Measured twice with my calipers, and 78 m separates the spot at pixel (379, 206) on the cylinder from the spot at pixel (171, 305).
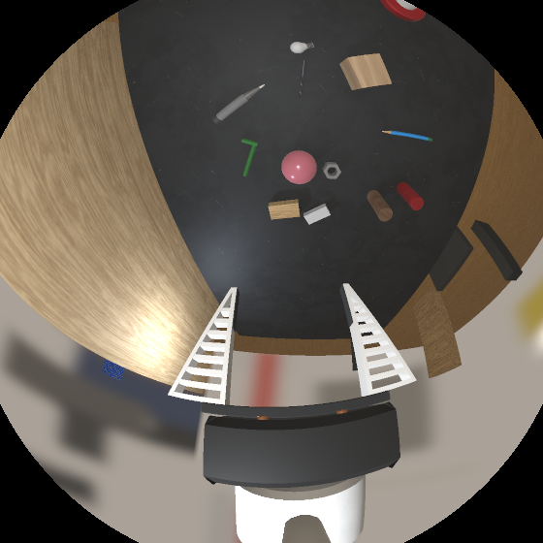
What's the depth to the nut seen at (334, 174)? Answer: roughly 34 centimetres
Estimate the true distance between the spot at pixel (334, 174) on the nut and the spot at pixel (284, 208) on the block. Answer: roughly 14 centimetres
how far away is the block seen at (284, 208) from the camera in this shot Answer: roughly 41 centimetres
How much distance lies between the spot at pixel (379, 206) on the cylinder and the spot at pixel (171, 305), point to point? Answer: About 78 centimetres, going by the photo. Is 78 m a typo?
